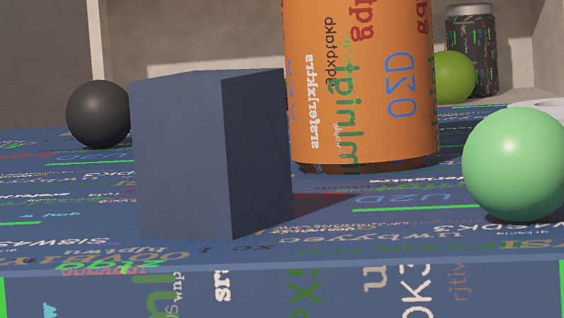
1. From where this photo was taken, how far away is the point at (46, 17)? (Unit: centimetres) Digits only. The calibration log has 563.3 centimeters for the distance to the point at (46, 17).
563.3
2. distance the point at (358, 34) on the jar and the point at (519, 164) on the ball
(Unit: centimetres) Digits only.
20.7
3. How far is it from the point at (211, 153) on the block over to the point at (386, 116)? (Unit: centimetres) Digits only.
18.6
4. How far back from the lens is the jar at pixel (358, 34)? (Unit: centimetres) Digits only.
85.8
